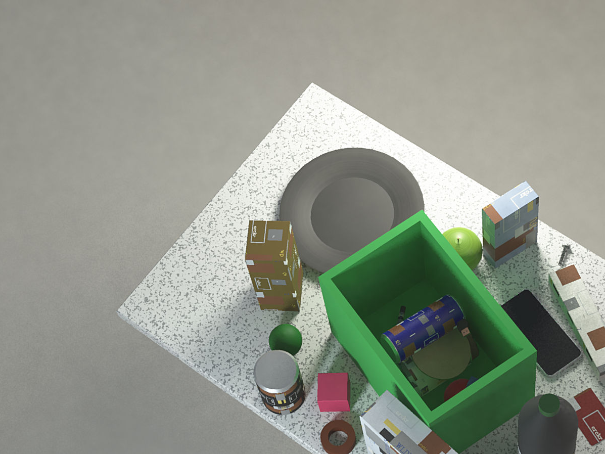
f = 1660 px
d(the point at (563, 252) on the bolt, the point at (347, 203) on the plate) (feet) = 1.3
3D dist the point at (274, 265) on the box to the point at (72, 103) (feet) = 4.8
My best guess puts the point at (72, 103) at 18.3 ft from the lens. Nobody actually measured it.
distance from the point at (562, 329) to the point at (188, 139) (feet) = 4.6
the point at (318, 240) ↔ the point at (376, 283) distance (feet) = 0.6
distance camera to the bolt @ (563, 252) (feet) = 9.2
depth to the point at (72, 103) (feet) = 13.1
